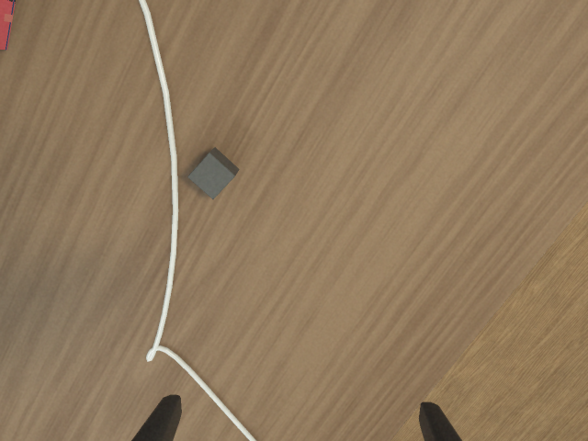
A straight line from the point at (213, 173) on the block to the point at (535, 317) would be 1258 mm long.
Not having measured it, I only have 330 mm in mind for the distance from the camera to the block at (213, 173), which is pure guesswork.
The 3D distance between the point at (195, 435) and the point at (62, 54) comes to 365 mm.
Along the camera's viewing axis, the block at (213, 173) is 347 mm out.
